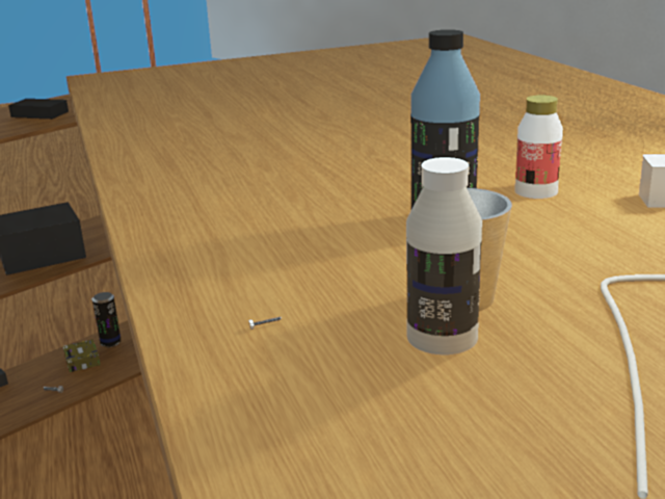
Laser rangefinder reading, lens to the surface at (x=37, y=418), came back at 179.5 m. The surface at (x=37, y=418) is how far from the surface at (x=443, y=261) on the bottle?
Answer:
149.2 cm
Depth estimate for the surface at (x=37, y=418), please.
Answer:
It looks closer to 179.5 cm, so I'd double-check that 179.5 m.
